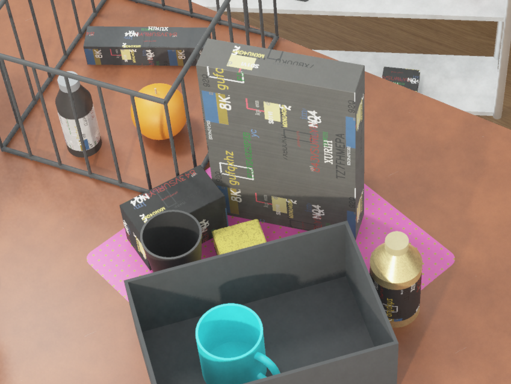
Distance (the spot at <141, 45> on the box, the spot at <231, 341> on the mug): 0.54 metres
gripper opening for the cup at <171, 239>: 0.08 metres
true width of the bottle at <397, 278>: 0.06 metres
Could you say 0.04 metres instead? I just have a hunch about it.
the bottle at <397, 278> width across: 0.06 metres
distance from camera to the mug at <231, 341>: 1.79 metres
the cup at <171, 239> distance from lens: 1.83 metres
